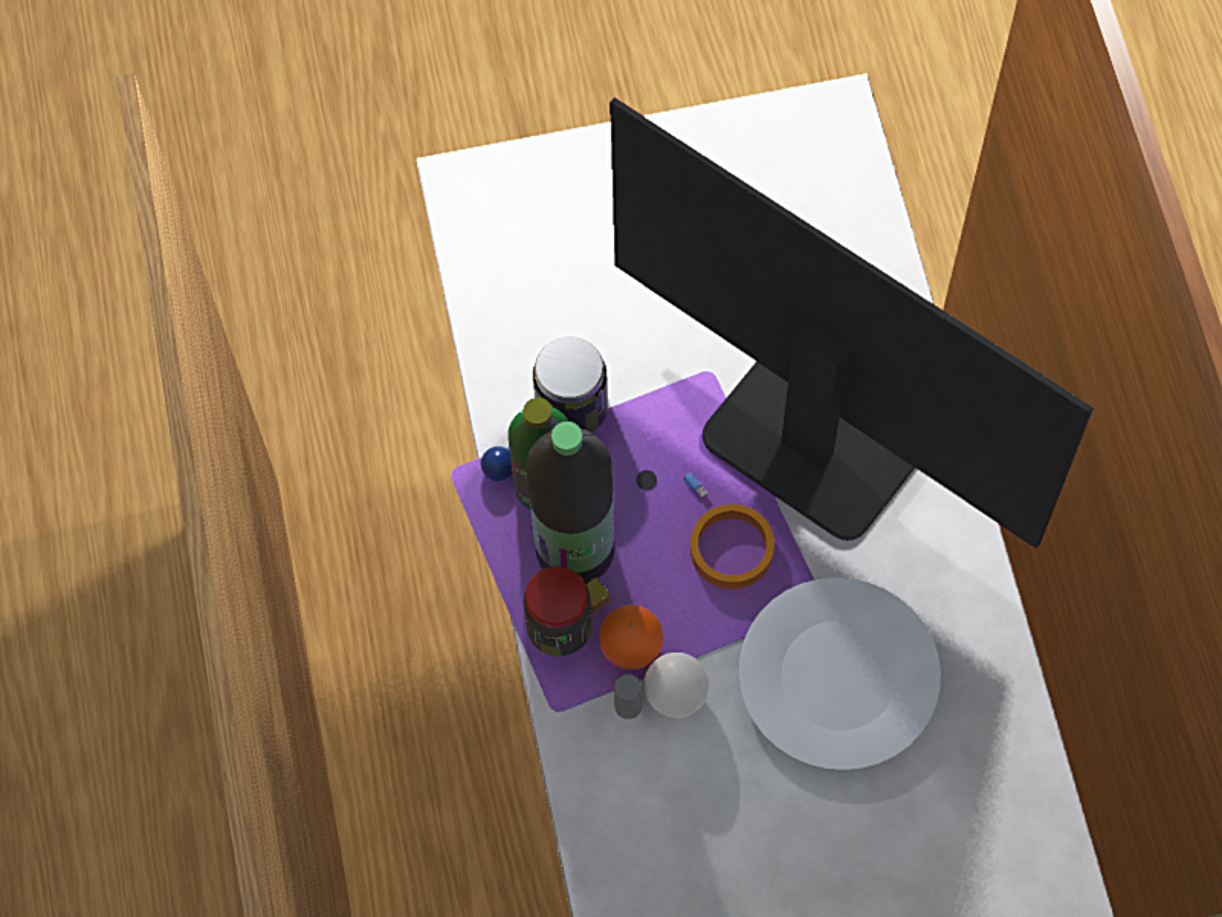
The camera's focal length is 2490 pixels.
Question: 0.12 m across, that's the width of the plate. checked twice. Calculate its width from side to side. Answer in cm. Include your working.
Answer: Actual size = 12.0 cm (your figure)
Answer: 12.0 cm
